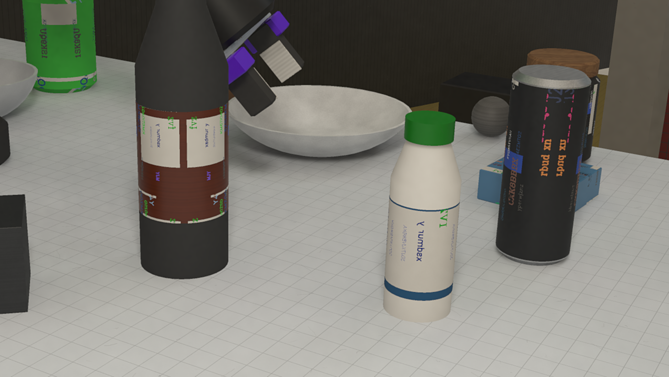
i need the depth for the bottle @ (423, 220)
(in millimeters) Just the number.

606

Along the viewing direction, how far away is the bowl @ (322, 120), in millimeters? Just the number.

1014

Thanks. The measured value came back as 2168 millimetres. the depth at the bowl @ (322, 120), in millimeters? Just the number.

2168

